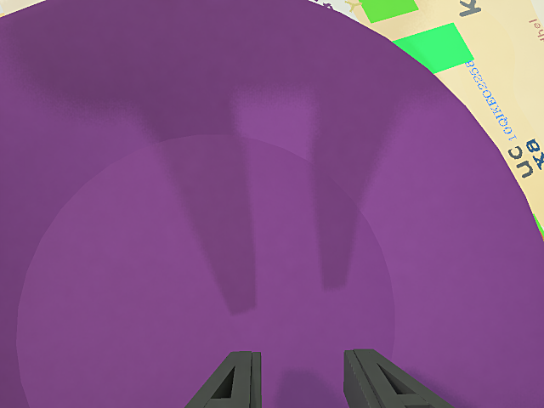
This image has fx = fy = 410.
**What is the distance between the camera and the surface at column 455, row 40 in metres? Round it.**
0.16

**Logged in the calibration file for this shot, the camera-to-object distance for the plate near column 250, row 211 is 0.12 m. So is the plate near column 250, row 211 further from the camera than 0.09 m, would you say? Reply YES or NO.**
YES

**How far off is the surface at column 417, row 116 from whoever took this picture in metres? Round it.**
0.12

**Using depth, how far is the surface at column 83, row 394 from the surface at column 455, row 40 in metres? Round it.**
0.17

